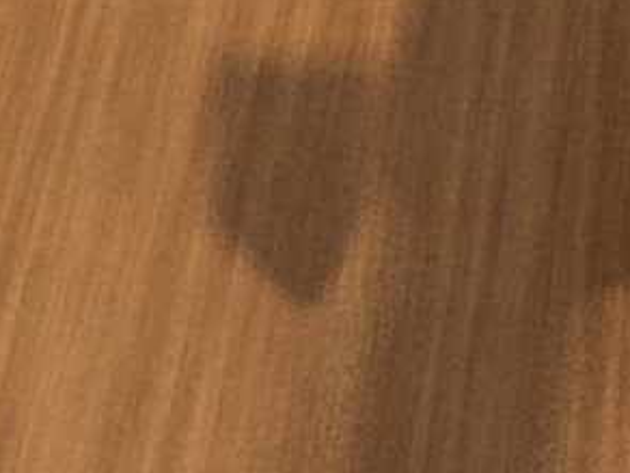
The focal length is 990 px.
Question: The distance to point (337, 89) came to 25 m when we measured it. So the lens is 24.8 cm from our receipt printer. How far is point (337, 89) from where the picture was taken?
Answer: About 24.7 cm, going by the photo. Is 25 m a typo?

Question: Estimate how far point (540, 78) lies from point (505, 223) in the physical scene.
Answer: 3.9 cm

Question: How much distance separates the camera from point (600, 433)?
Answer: 22.3 cm

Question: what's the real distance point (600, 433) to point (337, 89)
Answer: 10.4 cm

